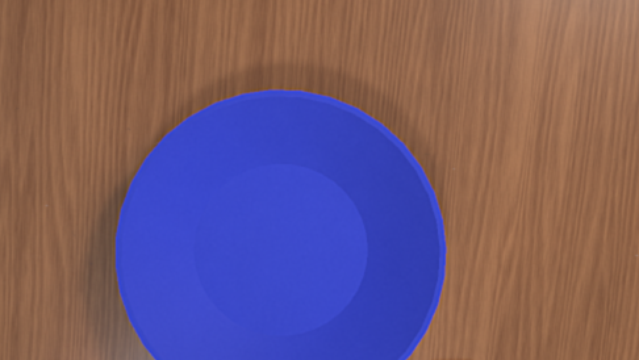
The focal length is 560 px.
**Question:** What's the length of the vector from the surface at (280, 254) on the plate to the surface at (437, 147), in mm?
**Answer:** 95 millimetres

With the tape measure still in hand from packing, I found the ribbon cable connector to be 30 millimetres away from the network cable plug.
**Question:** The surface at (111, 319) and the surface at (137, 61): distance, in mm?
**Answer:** 133 millimetres

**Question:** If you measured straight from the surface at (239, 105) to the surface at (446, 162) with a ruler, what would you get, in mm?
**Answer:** 108 millimetres

